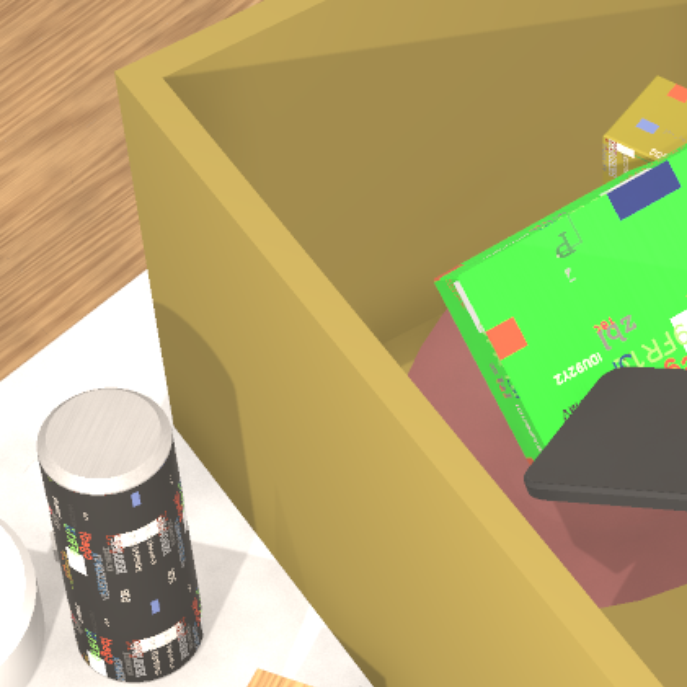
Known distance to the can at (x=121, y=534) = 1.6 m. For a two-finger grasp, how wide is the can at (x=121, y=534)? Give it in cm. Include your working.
Depth: about 160.0 cm (given)
Endpoints: (58, 546), (186, 524)
Apparent span = sqrt((186 - 58)^2 + (546 - 524)^2) = 130 px
Focal length: about 4230 px
Actual span = depth * apparent span / focal length = 160.0 * 130 / 4230 = 4.9 cm
